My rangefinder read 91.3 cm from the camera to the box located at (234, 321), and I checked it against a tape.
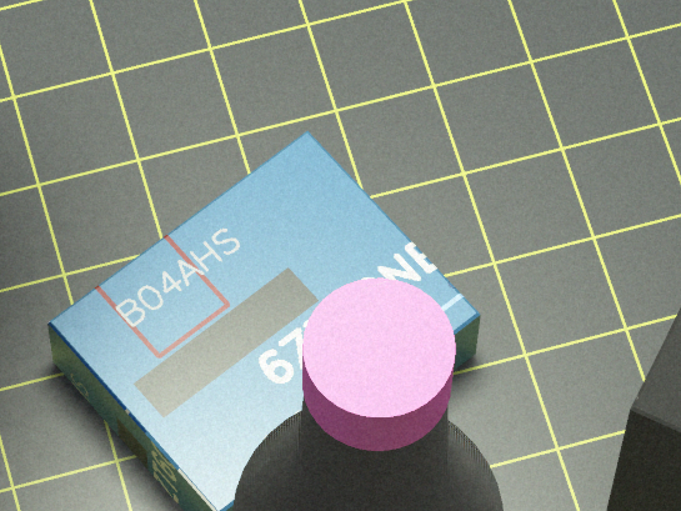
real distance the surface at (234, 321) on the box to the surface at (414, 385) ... 23.4 cm
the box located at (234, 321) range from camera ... 91.3 cm
